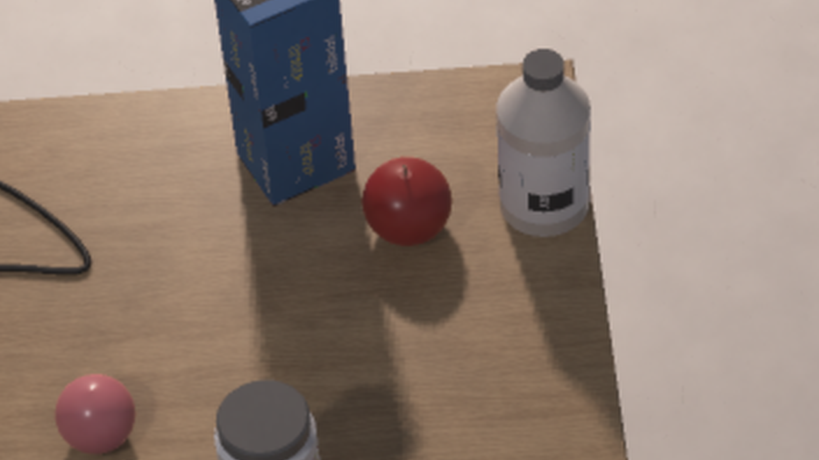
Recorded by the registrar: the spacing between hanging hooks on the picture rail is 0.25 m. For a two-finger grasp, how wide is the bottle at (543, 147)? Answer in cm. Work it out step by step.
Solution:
Distance from the camera ≈ 191.7 cm
Endpoints: (499, 142), (589, 142)
Size in the image = 589 − 499 = 90 px
Focal length ≈ 2610 px
Real size = distance from the camera × size in the image ÷ focal length = 191.7 × 90 ÷ 2610 = 6.6 cm
